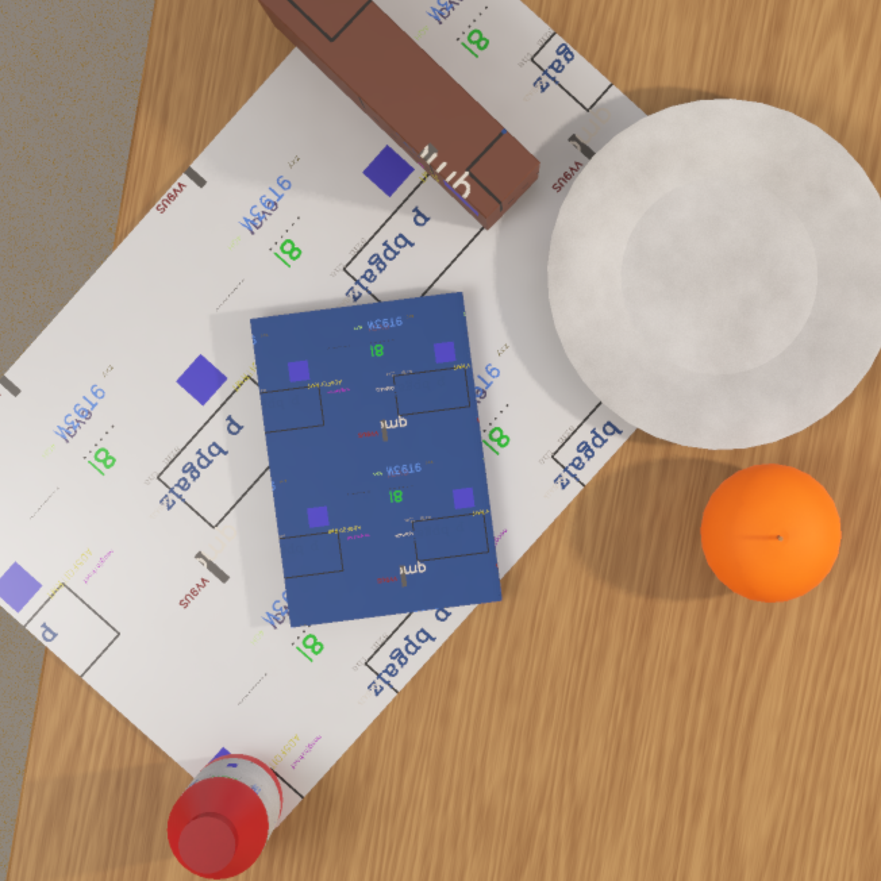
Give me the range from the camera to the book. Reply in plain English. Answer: I'd estimate 123.6 cm.
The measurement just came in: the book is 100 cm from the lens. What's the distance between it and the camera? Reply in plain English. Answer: The camera is 100 cm from the book.
